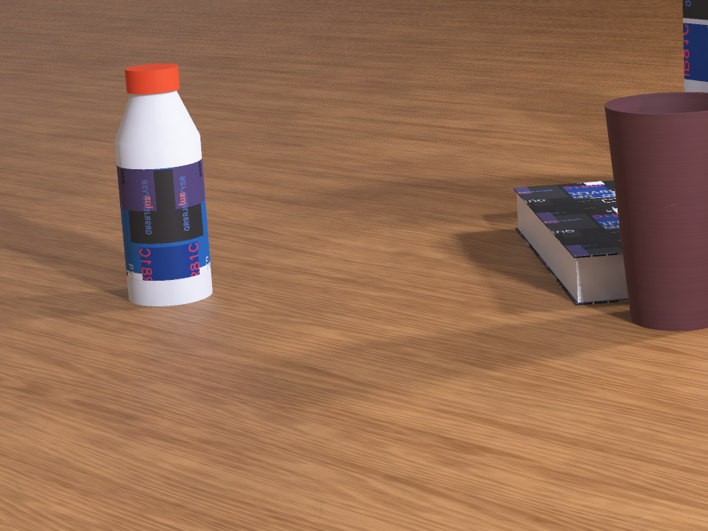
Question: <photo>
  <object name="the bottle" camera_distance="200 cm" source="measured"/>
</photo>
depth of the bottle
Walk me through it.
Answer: Depth ≈ 200.0 cm (given)
There's nothing to calculate: the depth is 200.0 cm.
